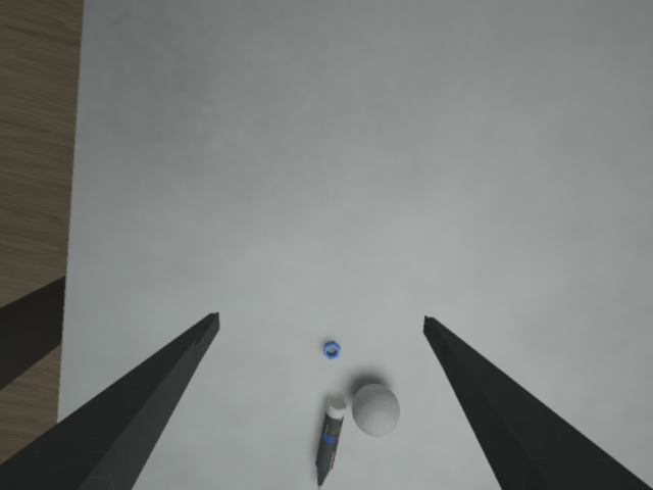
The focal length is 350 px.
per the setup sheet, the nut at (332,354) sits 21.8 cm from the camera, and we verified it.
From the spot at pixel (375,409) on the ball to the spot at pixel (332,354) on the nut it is 4 cm.
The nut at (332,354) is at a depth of 21.8 cm.
